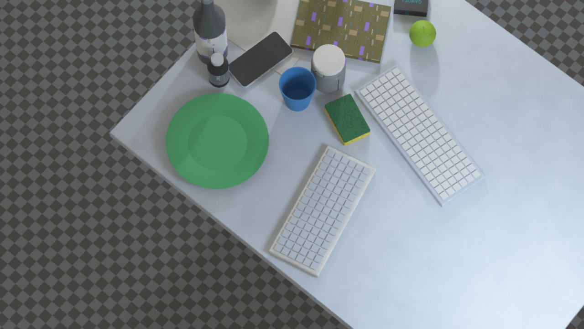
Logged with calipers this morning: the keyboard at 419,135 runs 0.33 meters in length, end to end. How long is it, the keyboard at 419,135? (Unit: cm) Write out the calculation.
Actual size = 33.0 cm (from the question)
There's nothing to calculate: the length is 33.0 cm.
